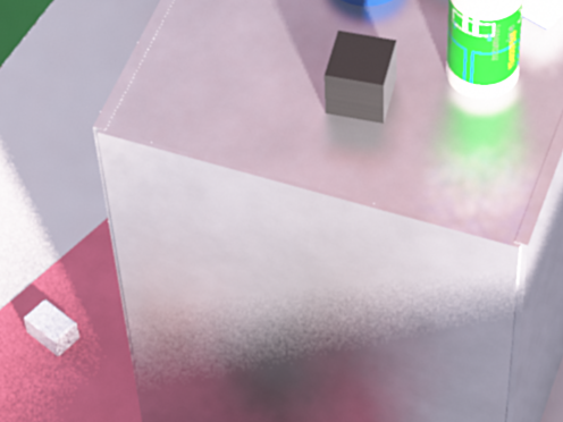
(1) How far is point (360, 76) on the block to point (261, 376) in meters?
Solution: 0.34 metres or so.
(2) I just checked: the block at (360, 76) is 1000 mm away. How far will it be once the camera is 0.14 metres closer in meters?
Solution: It works out to 0.86 metres.
